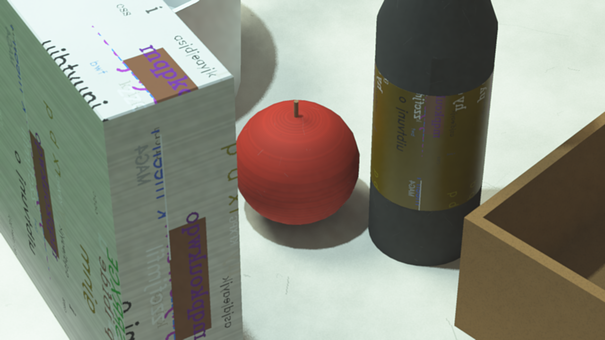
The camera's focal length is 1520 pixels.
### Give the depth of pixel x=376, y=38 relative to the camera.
The distance from the camera to pixel x=376, y=38 is 0.752 m.

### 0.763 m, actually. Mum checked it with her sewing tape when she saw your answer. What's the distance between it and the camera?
Relative to the camera, pixel x=376, y=38 sits at a depth of 0.763 m.

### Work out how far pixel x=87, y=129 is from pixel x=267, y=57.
The vector from pixel x=87, y=129 to pixel x=267, y=57 has a length of 0.358 m.

